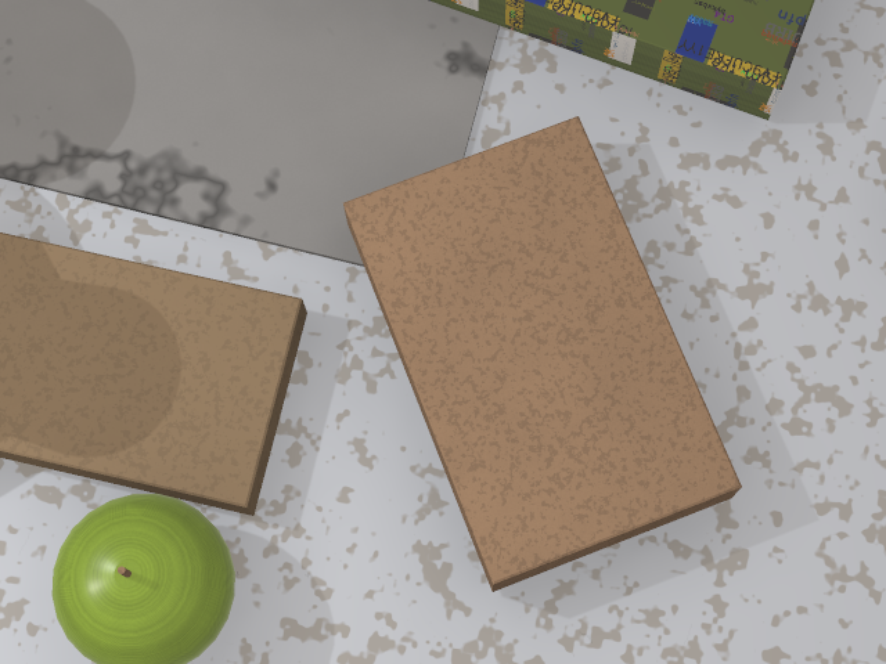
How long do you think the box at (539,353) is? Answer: 15.1 cm
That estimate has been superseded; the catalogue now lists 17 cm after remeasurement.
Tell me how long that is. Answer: 17 cm
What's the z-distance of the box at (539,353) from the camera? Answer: 66.5 cm
